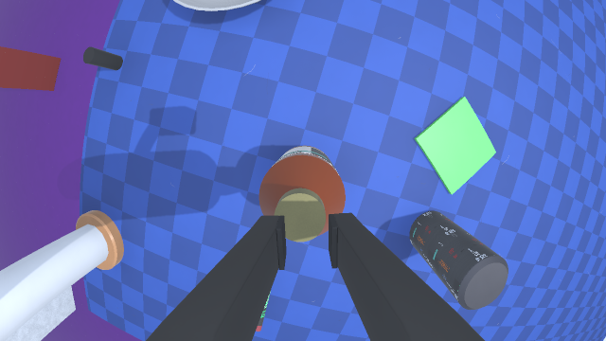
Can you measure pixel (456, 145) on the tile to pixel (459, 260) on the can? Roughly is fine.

15 centimetres

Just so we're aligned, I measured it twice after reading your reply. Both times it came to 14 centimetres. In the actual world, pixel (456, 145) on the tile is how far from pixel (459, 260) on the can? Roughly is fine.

14 centimetres

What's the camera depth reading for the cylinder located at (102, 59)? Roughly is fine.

23 centimetres

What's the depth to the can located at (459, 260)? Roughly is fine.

18 centimetres

